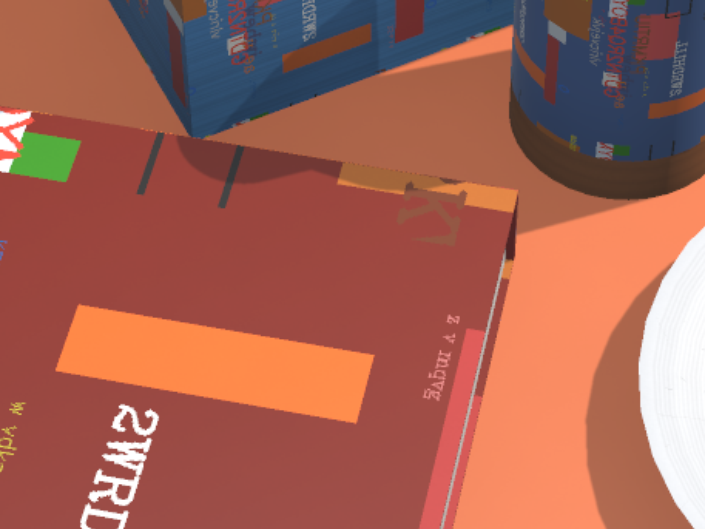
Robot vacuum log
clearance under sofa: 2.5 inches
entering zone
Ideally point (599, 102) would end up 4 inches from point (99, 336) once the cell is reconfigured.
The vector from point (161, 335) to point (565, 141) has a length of 5 inches.
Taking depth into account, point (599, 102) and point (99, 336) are 5 inches apart.
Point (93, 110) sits 28 inches from the camera.
